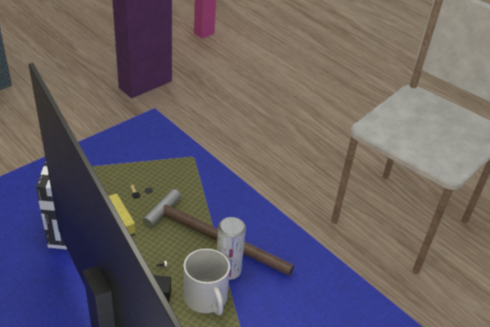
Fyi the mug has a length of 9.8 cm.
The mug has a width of 6.6 cm.
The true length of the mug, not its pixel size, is 9.8 cm.
